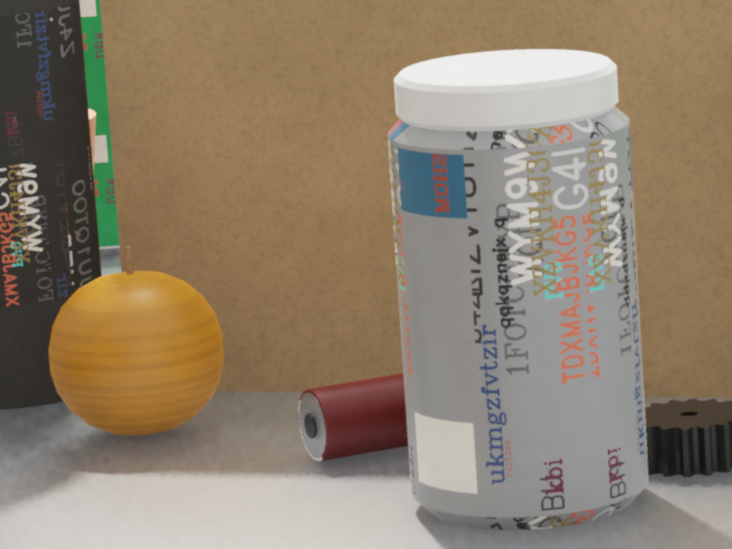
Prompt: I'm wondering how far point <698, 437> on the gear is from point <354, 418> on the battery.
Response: Approx. 0.13 metres

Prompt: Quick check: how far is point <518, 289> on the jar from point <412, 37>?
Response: Approx. 0.21 metres

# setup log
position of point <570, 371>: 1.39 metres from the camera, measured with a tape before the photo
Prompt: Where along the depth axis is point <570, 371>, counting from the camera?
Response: 1.39 metres

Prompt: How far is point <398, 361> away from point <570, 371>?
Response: Approx. 0.22 metres

